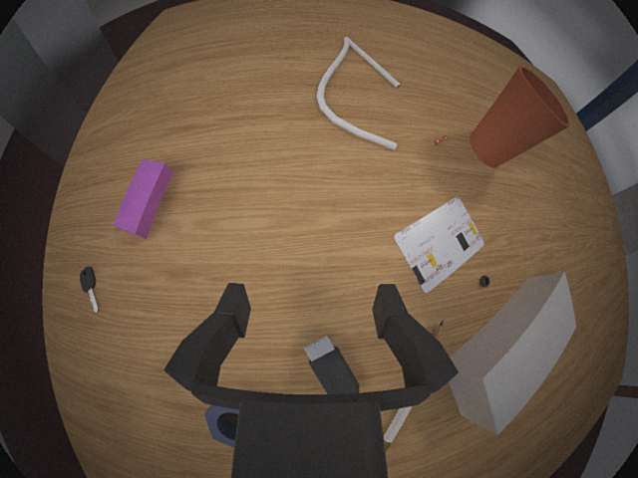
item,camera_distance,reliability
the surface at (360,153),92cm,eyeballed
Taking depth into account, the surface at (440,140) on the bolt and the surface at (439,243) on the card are 11cm apart.
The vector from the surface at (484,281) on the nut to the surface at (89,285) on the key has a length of 36.7cm.
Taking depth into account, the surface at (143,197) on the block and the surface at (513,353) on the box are 30.5cm apart.
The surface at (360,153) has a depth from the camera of 19.6cm.
